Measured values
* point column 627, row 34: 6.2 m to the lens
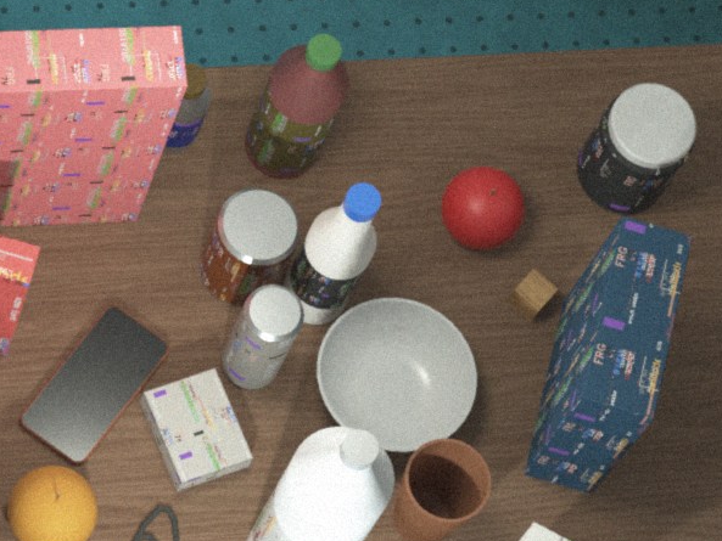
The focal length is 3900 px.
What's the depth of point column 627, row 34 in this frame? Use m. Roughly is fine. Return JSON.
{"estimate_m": 6.2}
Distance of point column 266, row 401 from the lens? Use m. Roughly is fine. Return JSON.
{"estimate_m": 4.6}
